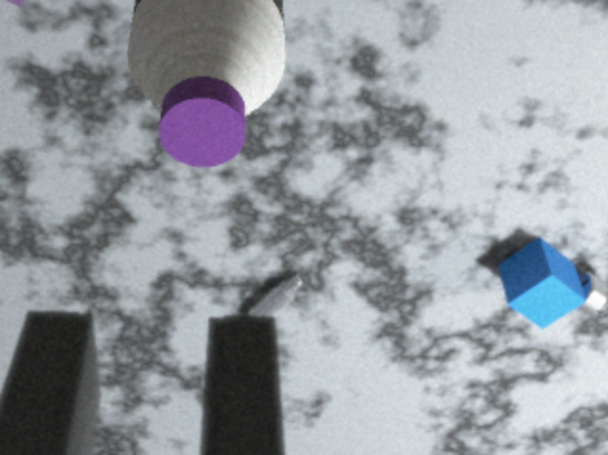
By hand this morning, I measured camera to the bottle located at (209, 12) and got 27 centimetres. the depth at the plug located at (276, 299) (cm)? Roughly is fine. 45
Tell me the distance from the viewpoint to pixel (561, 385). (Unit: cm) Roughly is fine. 51
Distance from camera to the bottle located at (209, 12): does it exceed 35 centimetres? no
